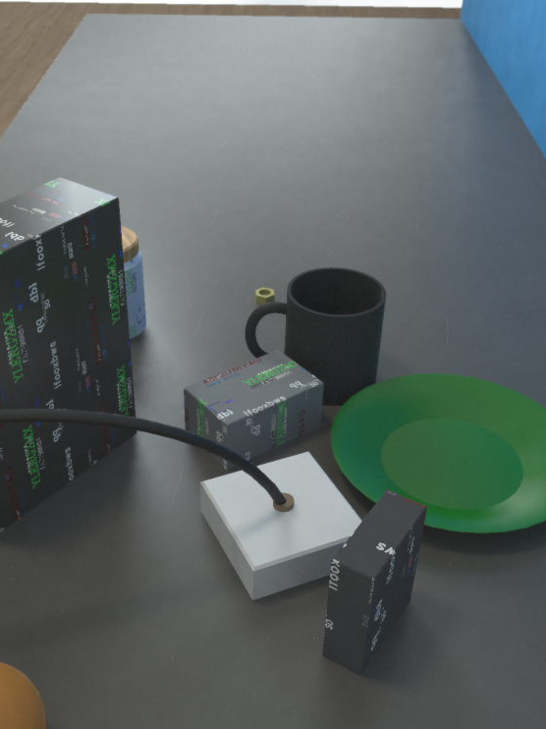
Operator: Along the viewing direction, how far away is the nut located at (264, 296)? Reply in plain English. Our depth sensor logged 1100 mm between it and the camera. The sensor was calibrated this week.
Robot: The camera is 1100 mm from the nut located at (264, 296).
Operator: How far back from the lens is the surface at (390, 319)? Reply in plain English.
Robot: It's 1085 mm away.
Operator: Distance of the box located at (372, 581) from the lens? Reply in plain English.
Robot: Depth: 607 mm.
